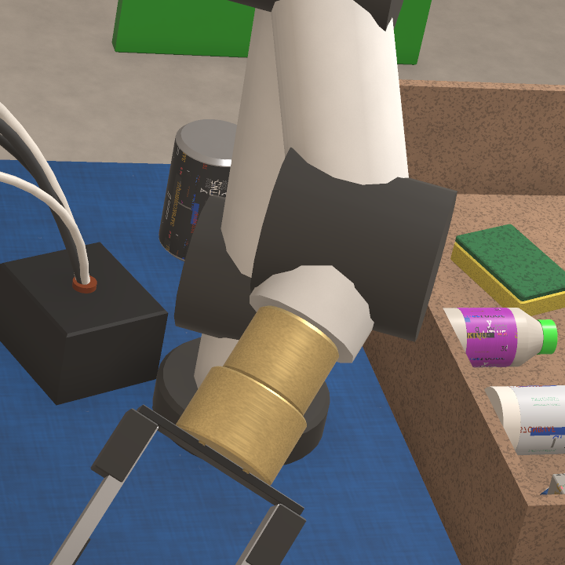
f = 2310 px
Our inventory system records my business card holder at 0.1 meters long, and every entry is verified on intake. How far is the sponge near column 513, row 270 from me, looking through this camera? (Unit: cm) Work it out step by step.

Physical size ≈ 10.8 cm
Opposite edges: (470, 233), (557, 309)
Size in the image = √((557 - 470)² + (309 - 233)²) = 116 px
Distance from the camera = focal length × physical size / size in the image = 2310 × 10.8 / 116 = 215.1 cm
